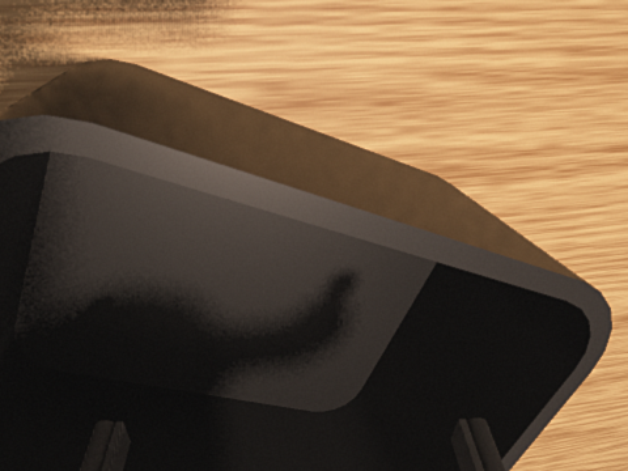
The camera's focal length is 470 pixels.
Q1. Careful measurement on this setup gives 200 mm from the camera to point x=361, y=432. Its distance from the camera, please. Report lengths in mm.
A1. 200 mm.

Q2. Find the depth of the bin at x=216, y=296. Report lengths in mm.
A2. 172 mm.

